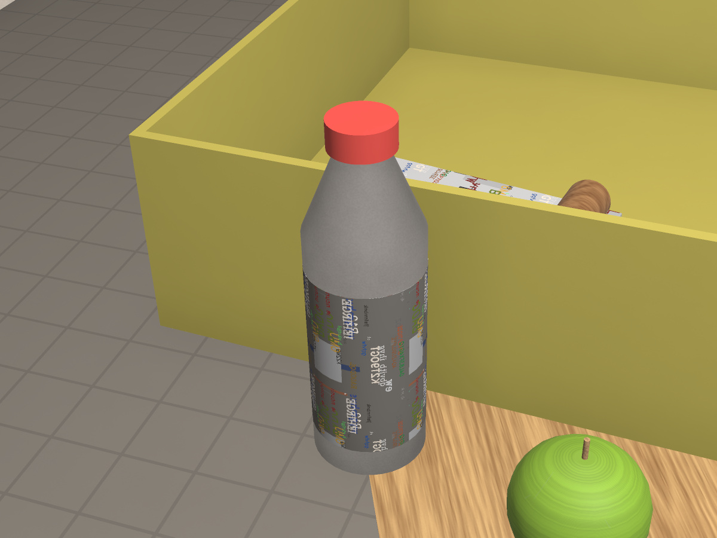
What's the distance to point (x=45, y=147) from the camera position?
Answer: 783 mm
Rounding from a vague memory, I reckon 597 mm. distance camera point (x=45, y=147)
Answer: 783 mm
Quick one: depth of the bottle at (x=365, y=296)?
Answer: 452 mm
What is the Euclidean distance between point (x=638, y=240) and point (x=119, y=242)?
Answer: 345 mm
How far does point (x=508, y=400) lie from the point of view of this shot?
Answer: 542 mm
